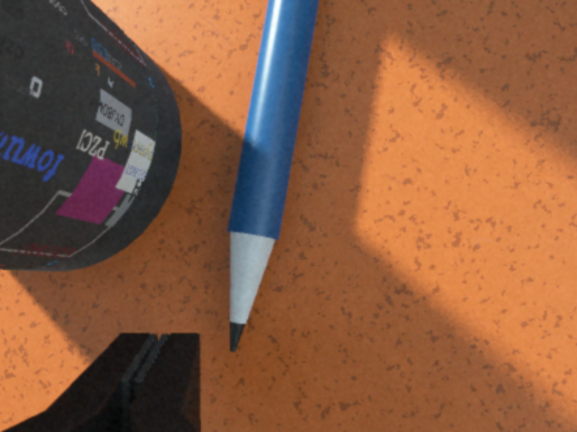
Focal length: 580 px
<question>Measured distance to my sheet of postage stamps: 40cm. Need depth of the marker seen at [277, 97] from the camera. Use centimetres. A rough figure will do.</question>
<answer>12cm</answer>
